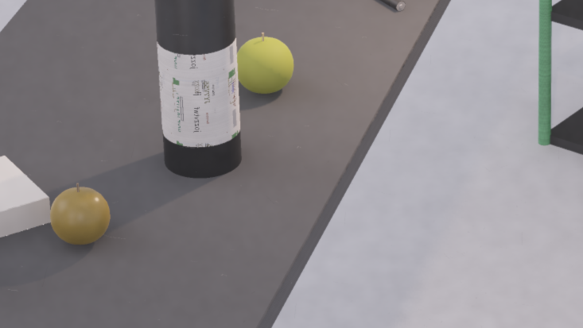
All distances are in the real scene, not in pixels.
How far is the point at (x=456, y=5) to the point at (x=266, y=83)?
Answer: 6.8 feet.
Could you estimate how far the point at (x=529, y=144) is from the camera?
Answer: 16.4 feet.
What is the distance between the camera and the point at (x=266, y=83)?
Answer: 11.4 feet.
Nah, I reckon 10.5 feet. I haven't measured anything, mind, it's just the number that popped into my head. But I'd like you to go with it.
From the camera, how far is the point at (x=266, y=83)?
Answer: 11.4 feet.
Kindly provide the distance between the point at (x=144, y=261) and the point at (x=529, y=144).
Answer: 6.3 feet.
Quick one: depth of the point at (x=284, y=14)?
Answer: 12.1 feet.
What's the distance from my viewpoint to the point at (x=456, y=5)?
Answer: 18 feet.
